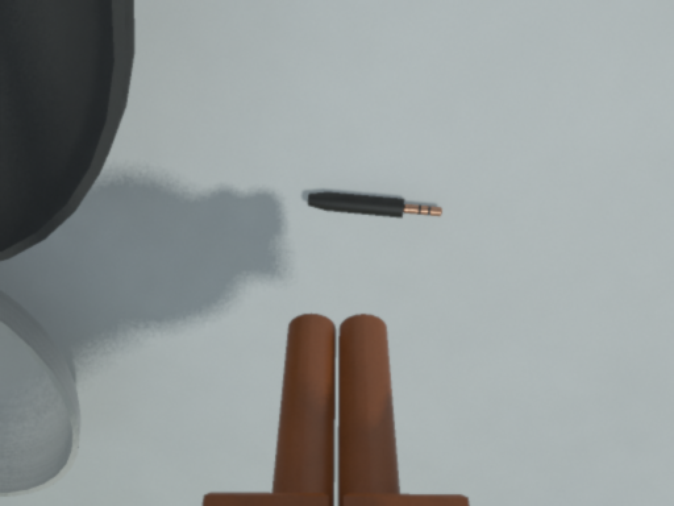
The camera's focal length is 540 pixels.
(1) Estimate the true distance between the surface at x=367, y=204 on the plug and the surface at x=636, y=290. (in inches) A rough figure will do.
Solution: Going straight from the surface at x=367, y=204 on the plug to the surface at x=636, y=290 covers 4 inches.
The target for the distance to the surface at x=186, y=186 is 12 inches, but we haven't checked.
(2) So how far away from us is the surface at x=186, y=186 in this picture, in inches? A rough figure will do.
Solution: Measured from the camera, the surface at x=186, y=186 is 8 inches away.
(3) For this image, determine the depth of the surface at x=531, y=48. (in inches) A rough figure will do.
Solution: The surface at x=531, y=48 has a depth from the camera of 7 inches.
